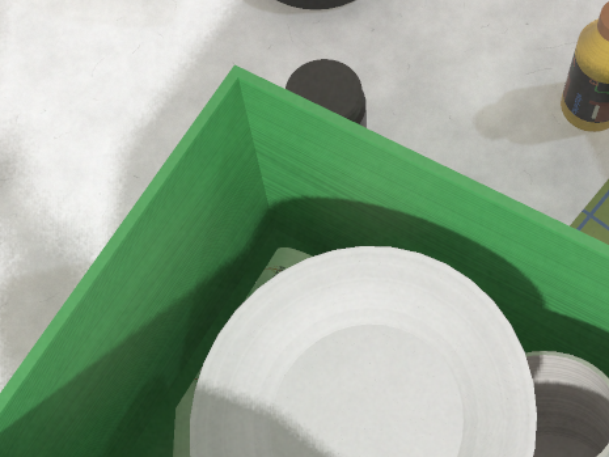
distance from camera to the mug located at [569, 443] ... 676 mm
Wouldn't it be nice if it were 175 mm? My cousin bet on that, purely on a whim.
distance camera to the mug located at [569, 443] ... 676 mm
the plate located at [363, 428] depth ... 617 mm
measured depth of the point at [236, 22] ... 908 mm
